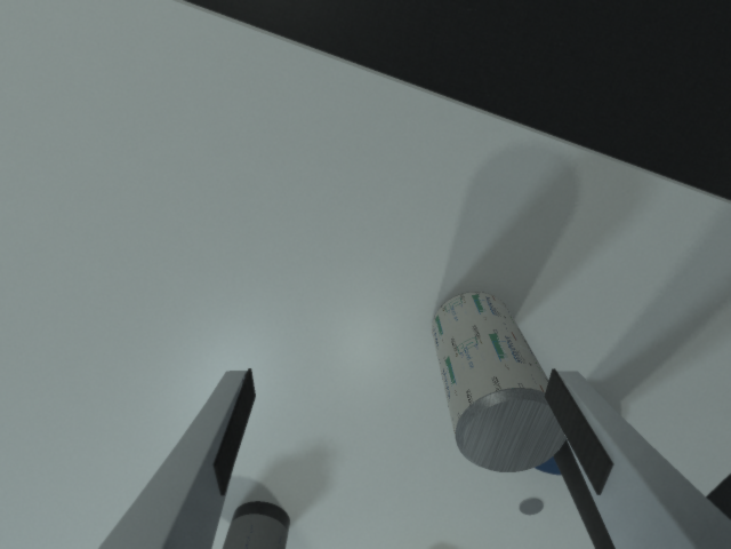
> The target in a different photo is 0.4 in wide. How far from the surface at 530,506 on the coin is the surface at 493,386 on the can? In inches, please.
11.8 in.
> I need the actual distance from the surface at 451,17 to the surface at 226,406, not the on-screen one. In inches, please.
37.5 in.
